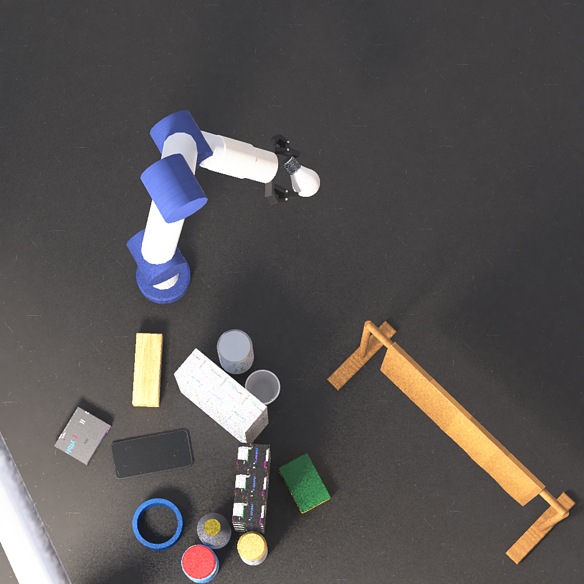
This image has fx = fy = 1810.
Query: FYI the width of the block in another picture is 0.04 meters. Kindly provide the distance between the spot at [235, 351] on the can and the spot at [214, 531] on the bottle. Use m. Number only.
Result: 0.33
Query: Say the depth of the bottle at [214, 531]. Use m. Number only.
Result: 3.26
